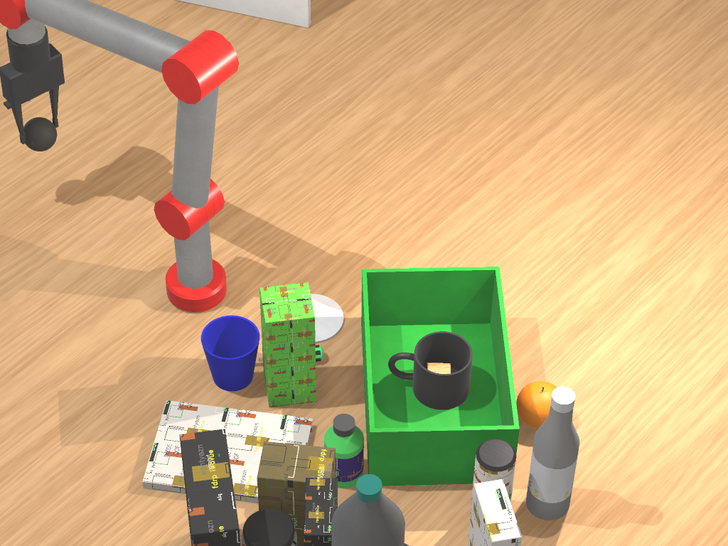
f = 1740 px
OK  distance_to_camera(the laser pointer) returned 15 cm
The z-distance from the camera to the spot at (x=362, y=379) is 253 cm.
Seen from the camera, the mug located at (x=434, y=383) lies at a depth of 245 cm.
